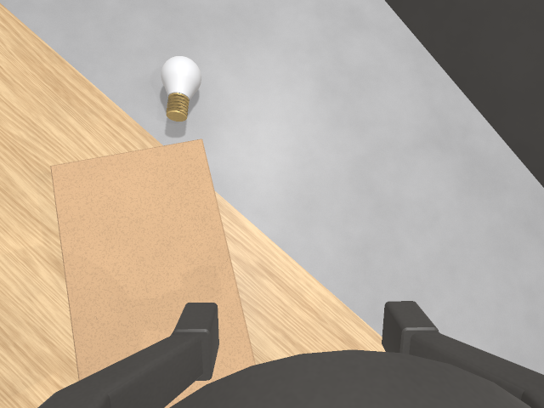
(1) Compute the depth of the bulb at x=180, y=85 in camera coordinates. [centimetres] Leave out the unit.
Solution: 27.6
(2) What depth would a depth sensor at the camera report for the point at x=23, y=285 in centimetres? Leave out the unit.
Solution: 24.7
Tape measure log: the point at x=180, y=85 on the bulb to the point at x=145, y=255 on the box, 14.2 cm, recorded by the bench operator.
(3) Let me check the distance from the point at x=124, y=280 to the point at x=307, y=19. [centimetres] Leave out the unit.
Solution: 29.4
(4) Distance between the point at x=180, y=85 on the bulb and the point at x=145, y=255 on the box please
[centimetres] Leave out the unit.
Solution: 14.2
